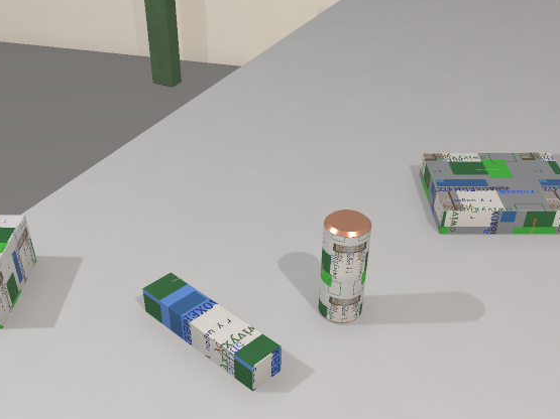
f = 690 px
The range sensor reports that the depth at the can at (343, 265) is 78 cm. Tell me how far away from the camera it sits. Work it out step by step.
Distance from the camera: about 78.0 cm (given)
No estimate is needed, so the answer is 78.0 cm.
